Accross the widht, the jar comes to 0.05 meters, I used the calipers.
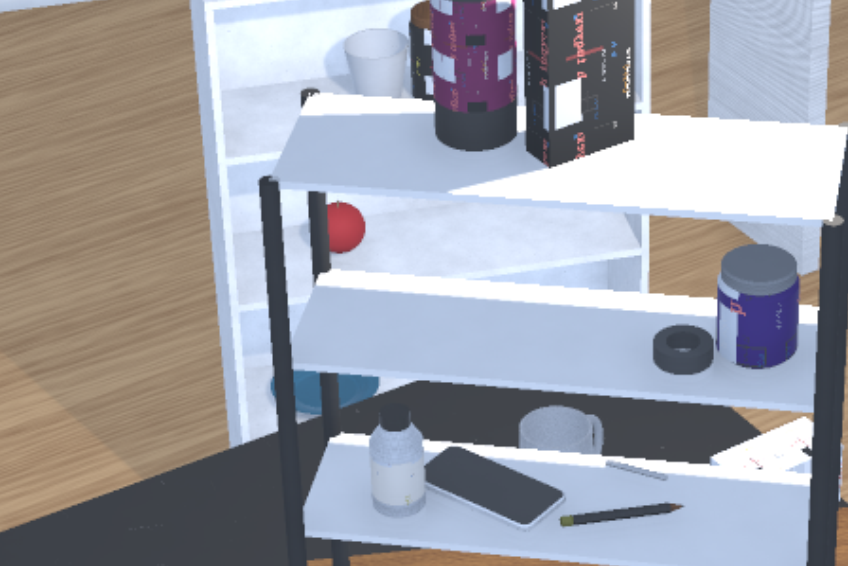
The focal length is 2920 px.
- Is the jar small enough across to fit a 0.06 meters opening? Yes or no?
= Yes.
